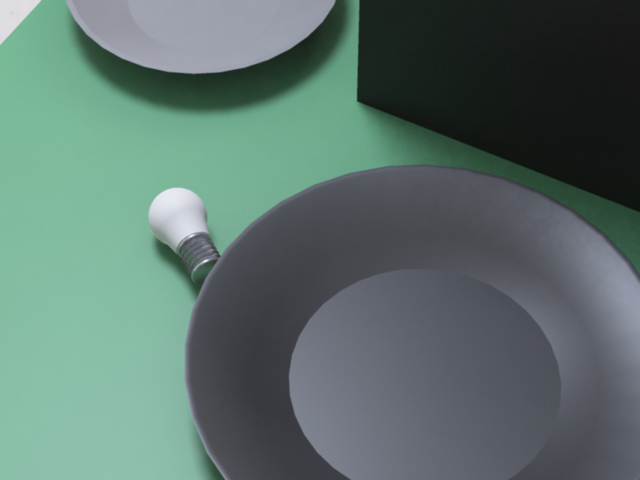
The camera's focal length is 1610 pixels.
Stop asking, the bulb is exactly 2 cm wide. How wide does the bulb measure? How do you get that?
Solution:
True size = 2.0 cm, as given
There's nothing to calculate: the width is 2.0 cm.
